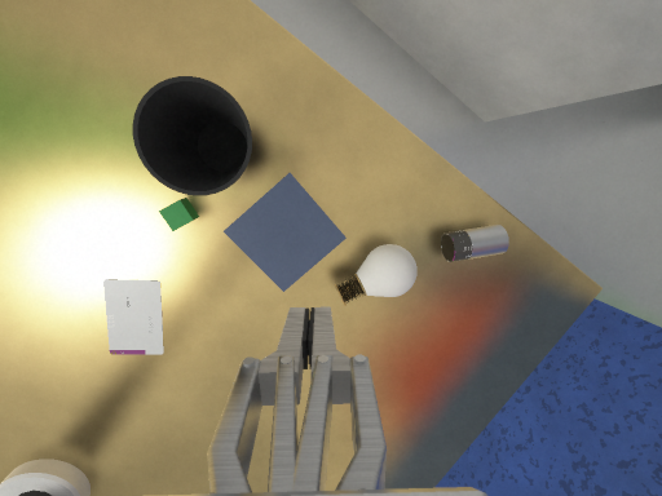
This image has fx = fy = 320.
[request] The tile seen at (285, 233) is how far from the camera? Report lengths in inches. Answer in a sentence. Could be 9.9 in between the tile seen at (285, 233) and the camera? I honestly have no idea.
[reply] Relative to the camera, the tile seen at (285, 233) sits at a depth of 13.1 in.
